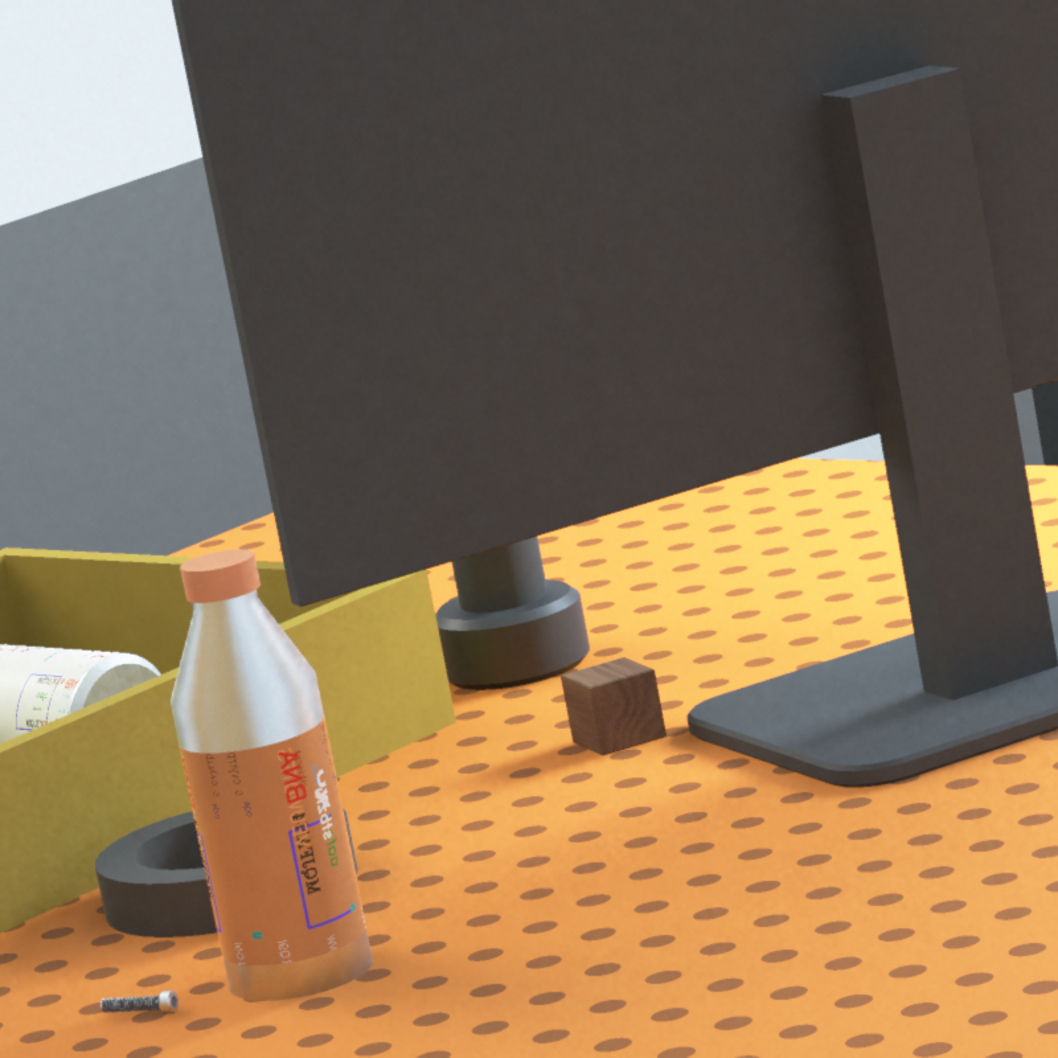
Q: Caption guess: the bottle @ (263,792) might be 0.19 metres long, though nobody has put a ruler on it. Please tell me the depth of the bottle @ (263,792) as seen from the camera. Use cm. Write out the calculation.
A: Actual size ≈ 18.1 cm
Opposite edges: (215, 552), (304, 995)
Size in the image = √((304 - 215)² + (995 - 552)²) = 452 px
Focal length ≈ 5280 px
Distance from the camera = focal length · actual size / size in the image = 5280 · 18.1 / 452 = 211.4 cm
